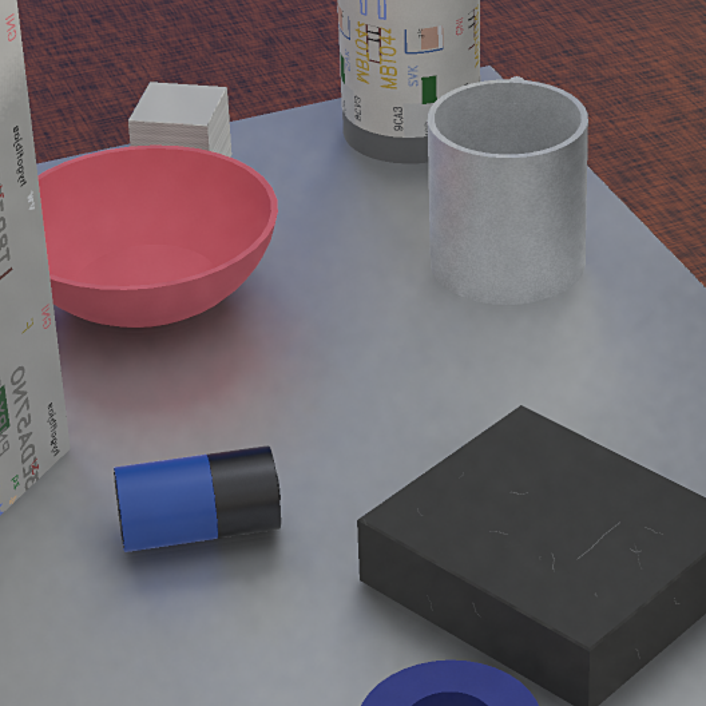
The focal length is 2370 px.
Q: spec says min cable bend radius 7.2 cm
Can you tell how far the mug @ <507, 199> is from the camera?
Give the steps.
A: Physical size ≈ 10.5 cm
Endpoints: (508, 79), (508, 304)
Size in the image = 304 - 79 = 225 px
Depth = focal length * physical size / size in the image = 2370 * 10.5 / 225 = 110.6 cm
